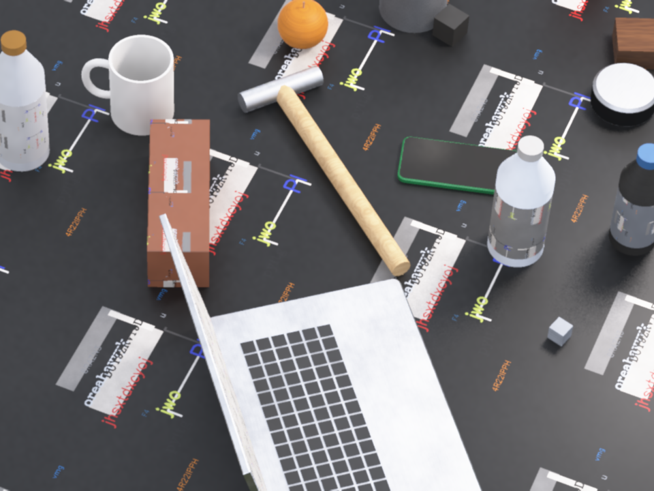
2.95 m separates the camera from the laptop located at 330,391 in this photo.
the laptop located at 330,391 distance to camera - 2.95 m
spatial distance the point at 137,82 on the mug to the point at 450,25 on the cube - 0.43 m
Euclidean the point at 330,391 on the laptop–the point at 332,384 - 0.01 m
